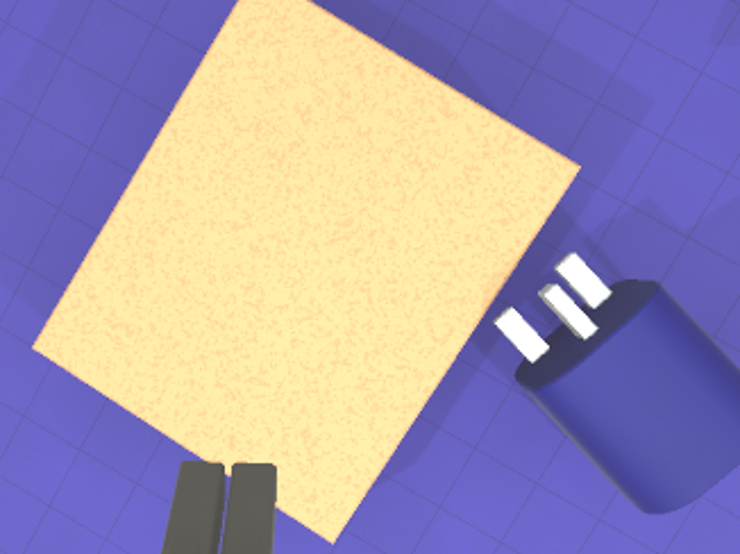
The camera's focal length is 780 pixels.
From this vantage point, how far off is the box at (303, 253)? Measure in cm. 20.4 centimetres
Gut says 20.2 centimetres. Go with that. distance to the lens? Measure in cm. 20.4 centimetres
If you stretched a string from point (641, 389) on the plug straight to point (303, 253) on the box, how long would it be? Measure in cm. 8.8 centimetres
